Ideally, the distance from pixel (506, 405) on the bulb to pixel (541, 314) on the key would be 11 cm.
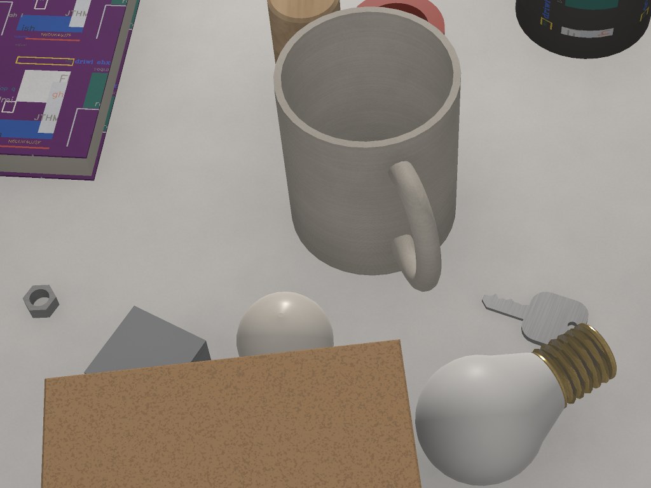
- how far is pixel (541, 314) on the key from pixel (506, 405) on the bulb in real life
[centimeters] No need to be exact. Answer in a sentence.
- It's about 8 cm.
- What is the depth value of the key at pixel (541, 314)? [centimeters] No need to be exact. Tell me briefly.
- About 56 cm from the camera.
